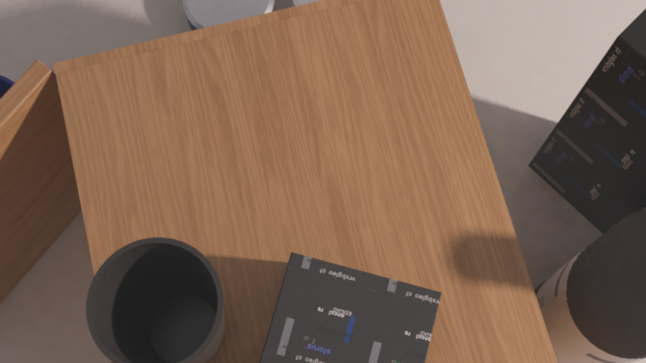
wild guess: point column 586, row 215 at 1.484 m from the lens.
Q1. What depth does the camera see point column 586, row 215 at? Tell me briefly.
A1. The range from the camera to point column 586, row 215 is 0.837 m.

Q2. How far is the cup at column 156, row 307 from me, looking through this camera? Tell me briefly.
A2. The distance between the lens and the cup at column 156, row 307 is 0.592 m.

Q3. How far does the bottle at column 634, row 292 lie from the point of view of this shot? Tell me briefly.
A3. The bottle at column 634, row 292 has a depth from the camera of 0.569 m.

